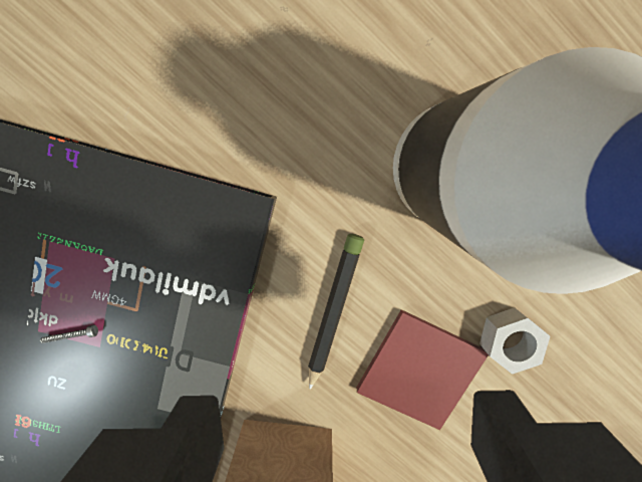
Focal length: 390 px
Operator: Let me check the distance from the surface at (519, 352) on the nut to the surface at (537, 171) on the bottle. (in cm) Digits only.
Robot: 15
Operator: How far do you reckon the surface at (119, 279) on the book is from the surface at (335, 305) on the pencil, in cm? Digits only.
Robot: 10.4
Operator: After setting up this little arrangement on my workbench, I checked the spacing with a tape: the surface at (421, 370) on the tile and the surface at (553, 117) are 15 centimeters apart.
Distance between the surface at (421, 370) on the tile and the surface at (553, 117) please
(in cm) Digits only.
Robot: 15
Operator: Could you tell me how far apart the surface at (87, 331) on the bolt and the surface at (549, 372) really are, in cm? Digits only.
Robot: 22.8
